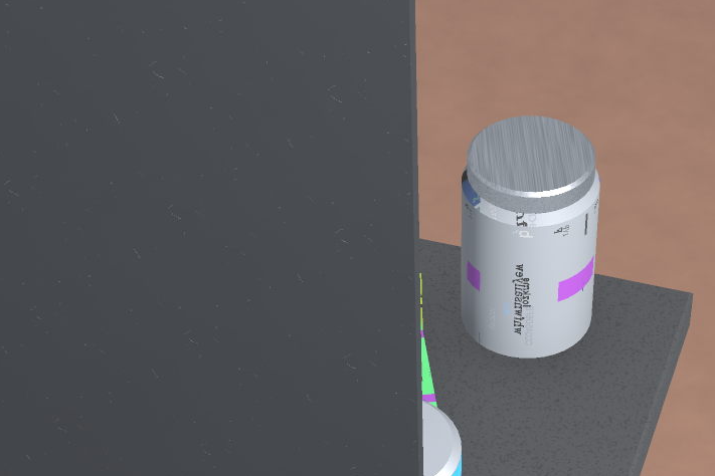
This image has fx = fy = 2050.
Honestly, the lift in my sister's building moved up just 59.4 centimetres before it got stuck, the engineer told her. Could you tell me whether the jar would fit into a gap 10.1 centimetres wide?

Yes

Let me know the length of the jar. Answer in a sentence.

The overall length of the jar works out to 13.8 centimetres.

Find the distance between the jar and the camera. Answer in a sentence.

The scene depth at the jar is 111.1 centimetres.

